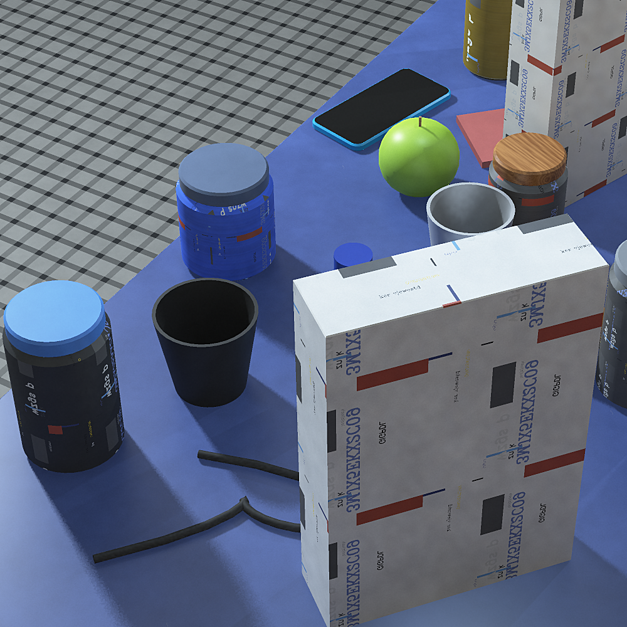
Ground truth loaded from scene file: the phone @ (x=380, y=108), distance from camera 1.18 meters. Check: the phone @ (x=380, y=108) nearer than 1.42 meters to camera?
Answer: yes
